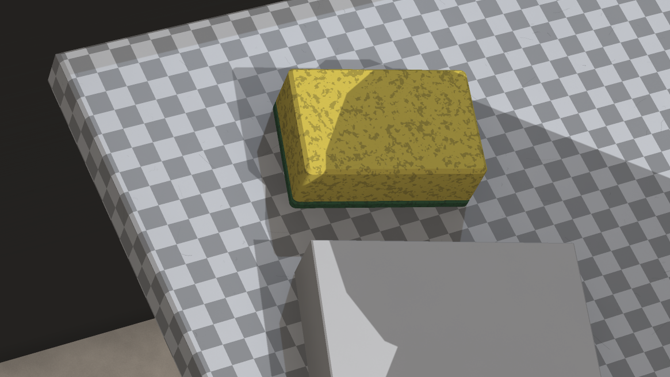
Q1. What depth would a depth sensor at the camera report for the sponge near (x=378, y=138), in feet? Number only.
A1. 4.3

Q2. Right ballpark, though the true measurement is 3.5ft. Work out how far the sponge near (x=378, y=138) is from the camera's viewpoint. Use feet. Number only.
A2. 3.5

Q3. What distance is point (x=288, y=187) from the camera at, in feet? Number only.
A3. 3.5

